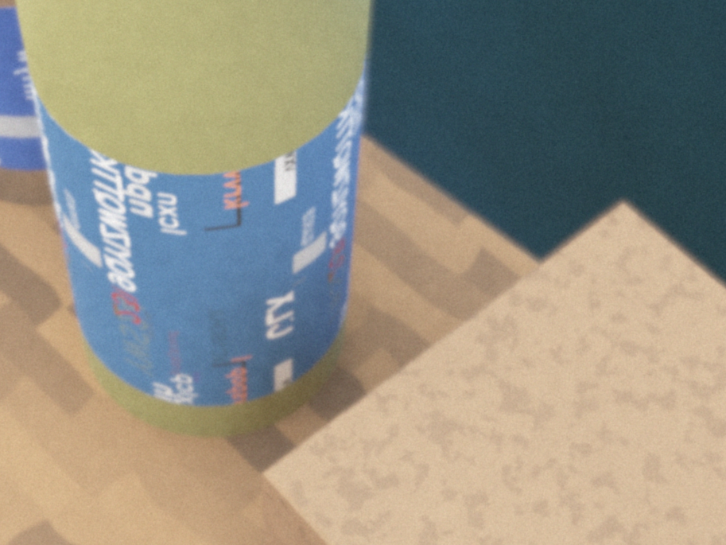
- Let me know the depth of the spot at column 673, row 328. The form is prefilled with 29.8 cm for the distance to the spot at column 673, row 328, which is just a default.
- 28.8 cm or so.
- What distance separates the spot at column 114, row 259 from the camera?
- It's 29.9 cm away.
